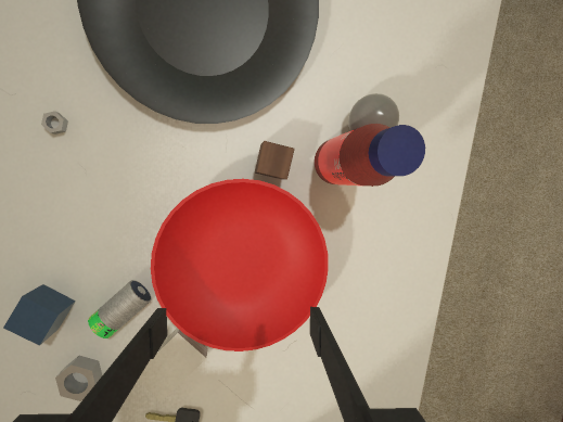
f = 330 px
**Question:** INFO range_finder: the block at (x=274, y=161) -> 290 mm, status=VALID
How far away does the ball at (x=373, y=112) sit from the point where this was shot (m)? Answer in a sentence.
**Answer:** The depth is 0.29 m.

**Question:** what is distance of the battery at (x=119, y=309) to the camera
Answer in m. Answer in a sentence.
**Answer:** That's 0.285 m.

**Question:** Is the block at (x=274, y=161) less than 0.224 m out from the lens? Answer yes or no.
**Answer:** no

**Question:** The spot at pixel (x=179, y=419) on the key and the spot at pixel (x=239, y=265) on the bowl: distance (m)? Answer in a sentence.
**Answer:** It comes to 0.174 m.

